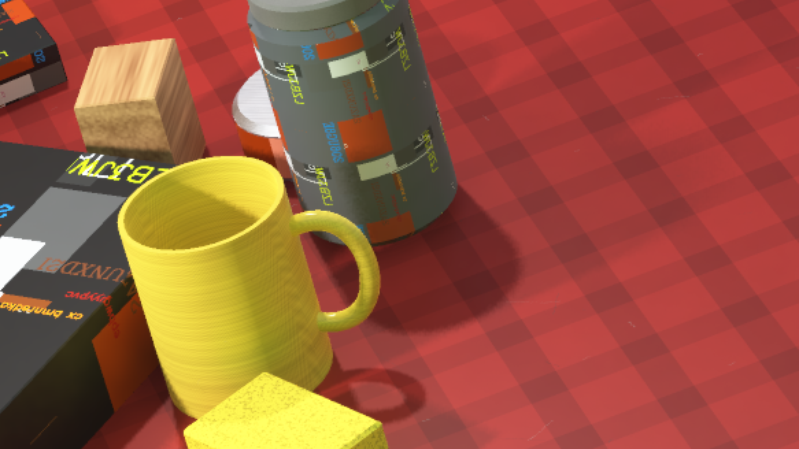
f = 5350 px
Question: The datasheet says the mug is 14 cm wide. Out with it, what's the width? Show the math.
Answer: Physical span ≈ 14.0 cm, as given
There's nothing to calculate: the width is 14.0 cm.
